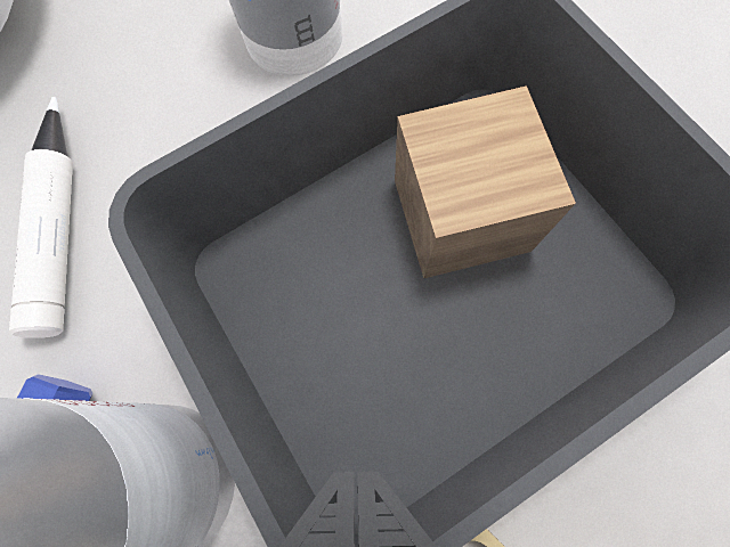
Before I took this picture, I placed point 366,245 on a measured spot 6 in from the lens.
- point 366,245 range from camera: 6 in
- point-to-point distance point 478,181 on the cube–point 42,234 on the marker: 5 in
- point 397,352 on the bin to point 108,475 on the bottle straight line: 3 in
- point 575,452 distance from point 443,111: 3 in
